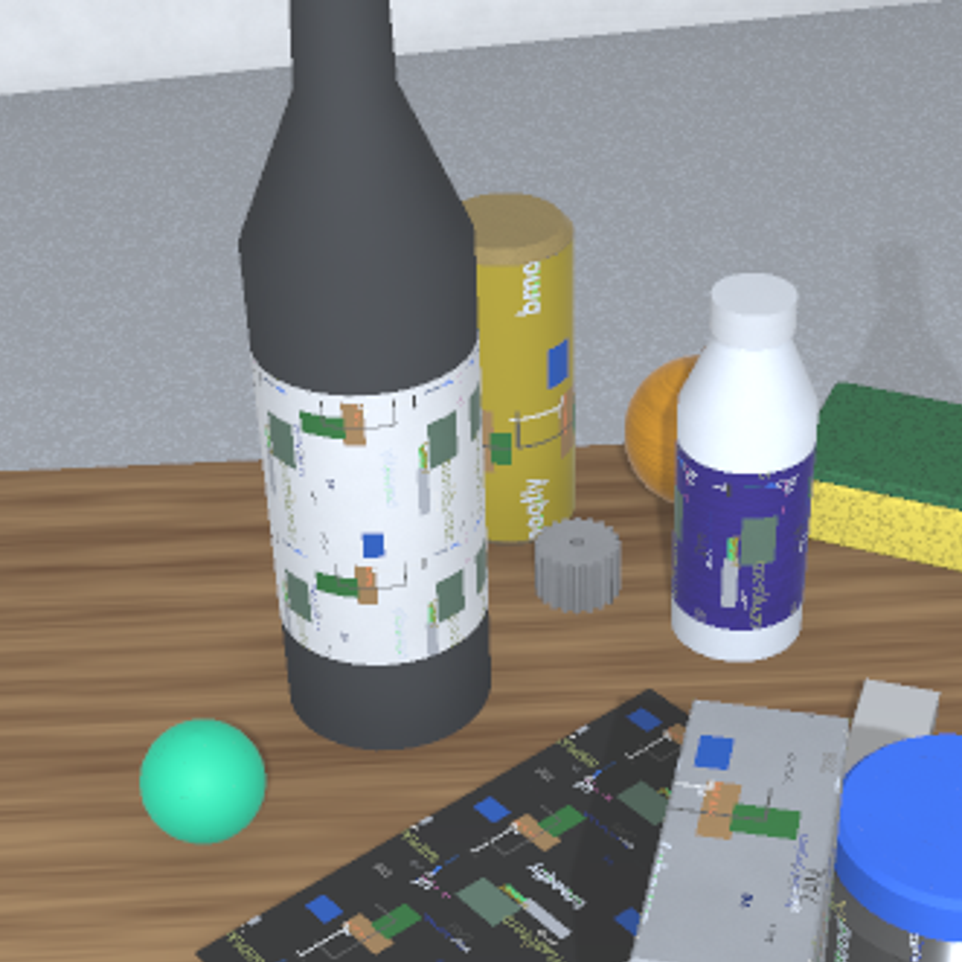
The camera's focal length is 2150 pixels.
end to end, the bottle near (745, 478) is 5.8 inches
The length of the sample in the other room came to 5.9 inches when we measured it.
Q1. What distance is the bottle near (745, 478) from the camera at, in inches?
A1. 29.8 inches

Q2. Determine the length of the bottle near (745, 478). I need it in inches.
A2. 5.8 inches

